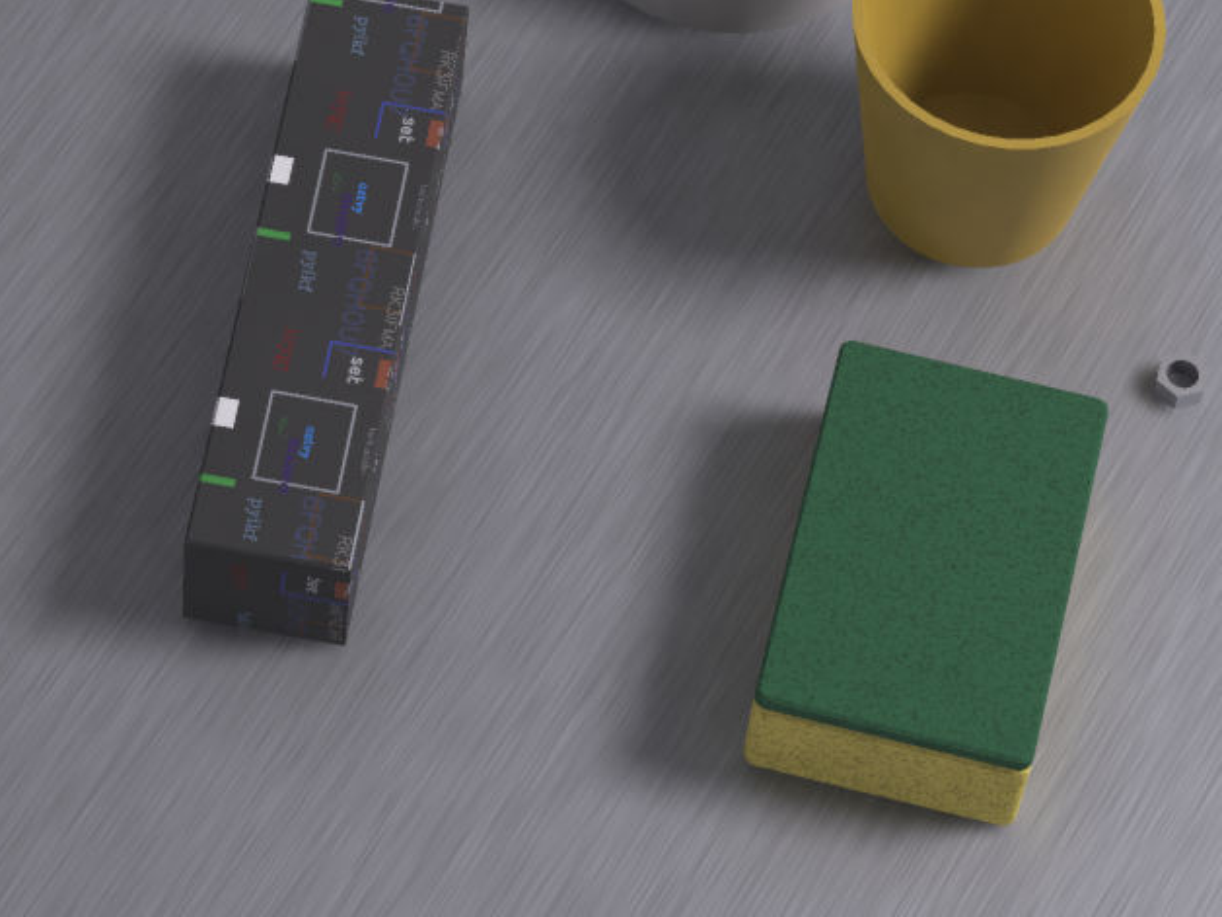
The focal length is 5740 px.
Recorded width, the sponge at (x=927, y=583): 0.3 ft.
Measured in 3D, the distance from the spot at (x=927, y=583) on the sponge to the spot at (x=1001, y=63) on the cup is 0.8 ft.
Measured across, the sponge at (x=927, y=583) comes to 0.3 ft.
